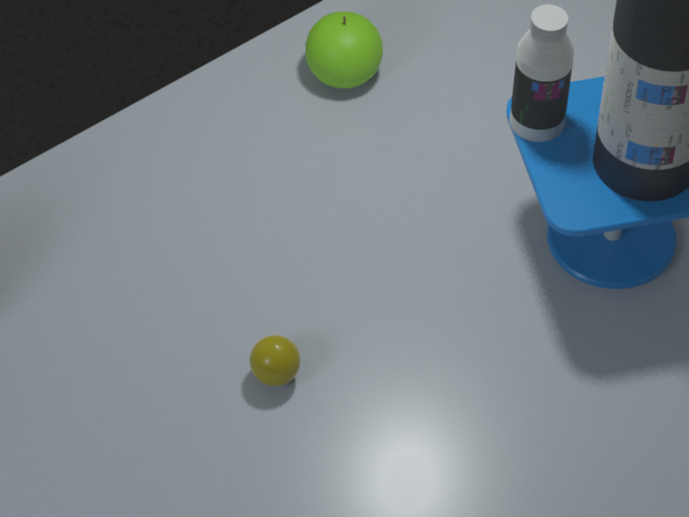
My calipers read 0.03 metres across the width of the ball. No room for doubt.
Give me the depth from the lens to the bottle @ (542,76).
1.3 metres
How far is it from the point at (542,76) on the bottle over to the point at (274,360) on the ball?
0.23 metres
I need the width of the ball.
0.03 metres
